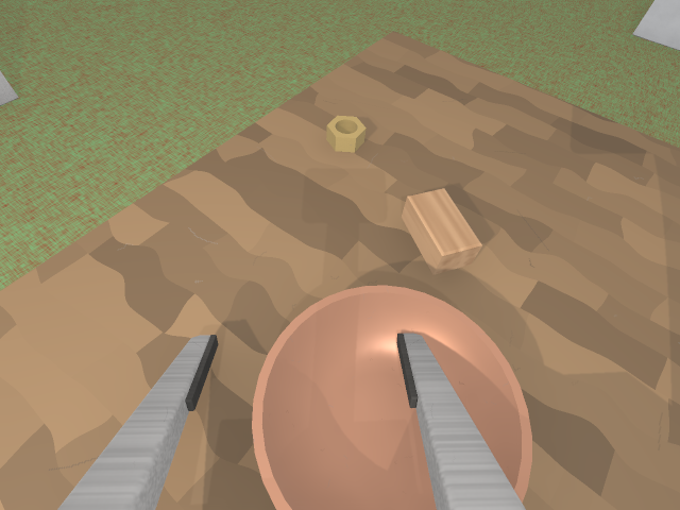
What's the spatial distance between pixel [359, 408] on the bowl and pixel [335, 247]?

about 7.4 cm

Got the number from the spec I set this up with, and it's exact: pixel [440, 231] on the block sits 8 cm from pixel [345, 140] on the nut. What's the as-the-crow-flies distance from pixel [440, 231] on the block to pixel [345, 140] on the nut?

8 cm

